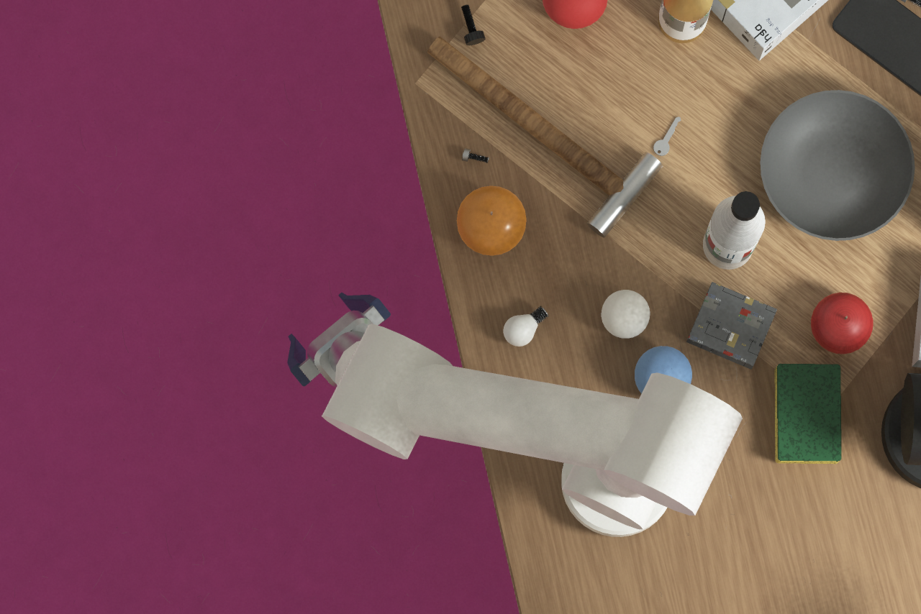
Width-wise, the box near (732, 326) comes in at 0.08 meters.
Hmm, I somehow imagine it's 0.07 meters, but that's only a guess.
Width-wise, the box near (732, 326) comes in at 0.08 meters.
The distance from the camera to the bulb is 3.26 meters.
